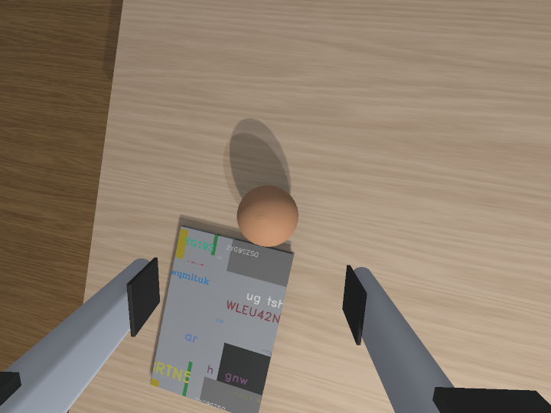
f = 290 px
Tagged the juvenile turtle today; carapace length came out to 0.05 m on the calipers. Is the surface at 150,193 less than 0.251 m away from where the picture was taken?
no
